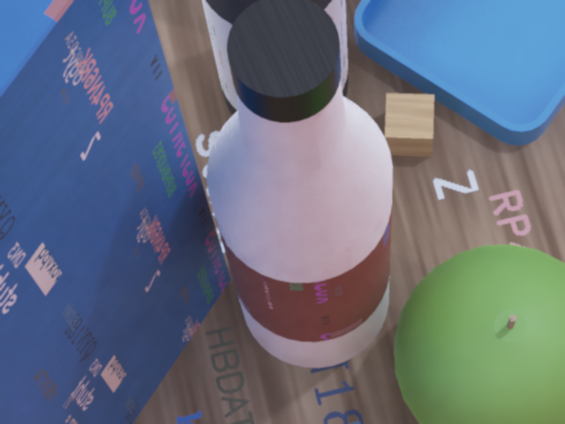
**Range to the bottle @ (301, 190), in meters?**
0.457 m.

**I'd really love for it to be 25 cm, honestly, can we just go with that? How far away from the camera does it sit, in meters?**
0.457 m.

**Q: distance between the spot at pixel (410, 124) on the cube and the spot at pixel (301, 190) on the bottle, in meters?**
0.177 m.

